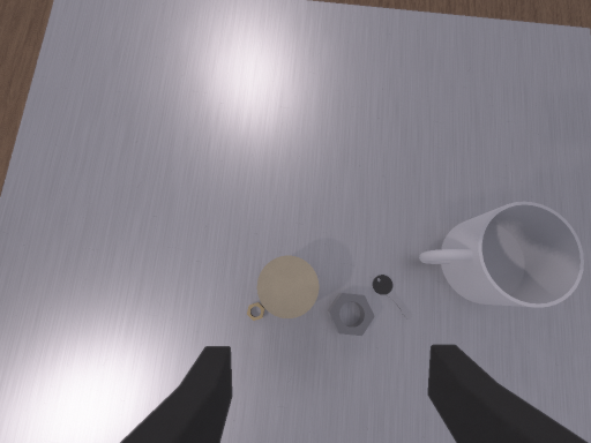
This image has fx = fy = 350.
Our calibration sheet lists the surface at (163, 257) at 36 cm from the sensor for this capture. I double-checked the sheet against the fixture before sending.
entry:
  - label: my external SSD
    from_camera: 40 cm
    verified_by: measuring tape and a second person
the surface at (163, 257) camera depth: 36 cm
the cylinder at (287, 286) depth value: 30 cm
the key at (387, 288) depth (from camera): 36 cm
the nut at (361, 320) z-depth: 34 cm
